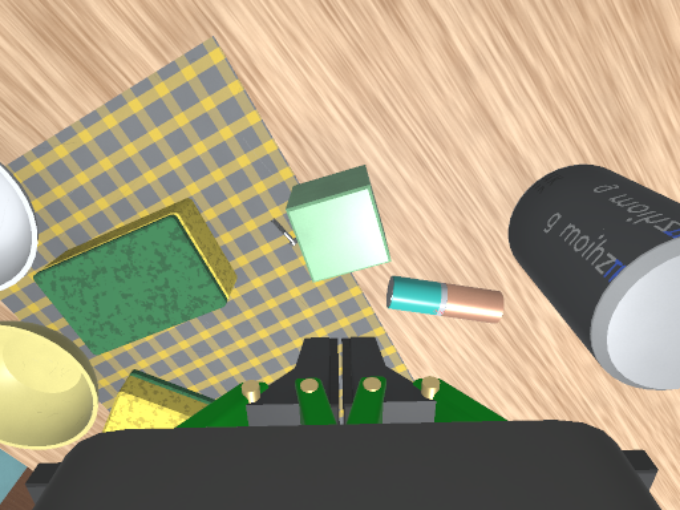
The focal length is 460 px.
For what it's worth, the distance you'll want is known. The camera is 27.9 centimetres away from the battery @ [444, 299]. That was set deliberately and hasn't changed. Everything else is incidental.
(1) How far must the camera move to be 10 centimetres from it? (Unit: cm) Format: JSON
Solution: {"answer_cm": 17.9}
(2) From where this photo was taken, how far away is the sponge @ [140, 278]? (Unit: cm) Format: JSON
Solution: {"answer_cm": 25.5}
